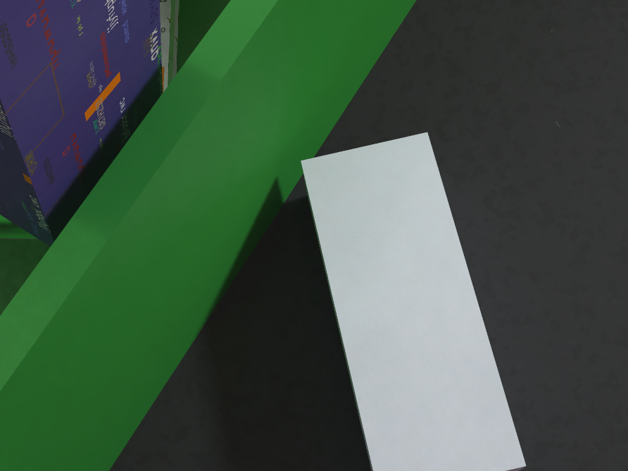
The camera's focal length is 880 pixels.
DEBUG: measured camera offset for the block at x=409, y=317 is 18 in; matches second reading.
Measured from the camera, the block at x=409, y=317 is 18 in away.
